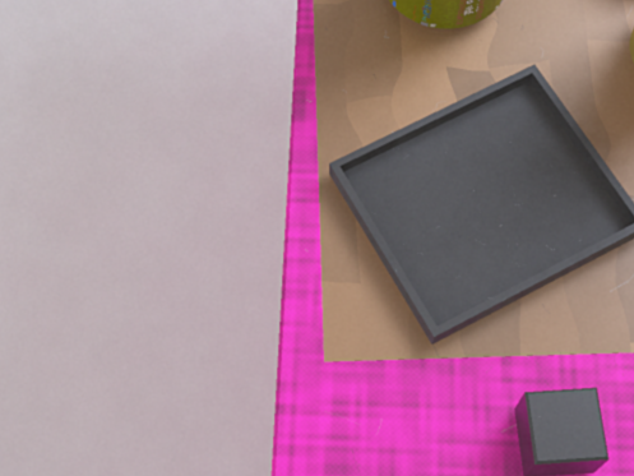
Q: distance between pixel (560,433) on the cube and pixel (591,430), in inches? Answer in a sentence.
A string stretched from pixel (560,433) on the cube to pixel (591,430) would measure 0.5 inches.
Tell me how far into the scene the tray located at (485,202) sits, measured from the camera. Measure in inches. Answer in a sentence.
The tray located at (485,202) is at a depth of 20.1 inches.
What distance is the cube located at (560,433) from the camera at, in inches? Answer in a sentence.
The camera sees the cube located at (560,433) at a depth of 17.3 inches.
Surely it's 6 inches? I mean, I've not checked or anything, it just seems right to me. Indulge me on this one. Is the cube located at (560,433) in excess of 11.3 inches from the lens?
yes
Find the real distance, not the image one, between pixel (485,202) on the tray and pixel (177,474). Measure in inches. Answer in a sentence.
The straight-line distance between pixel (485,202) on the tray and pixel (177,474) is 29.2 inches.
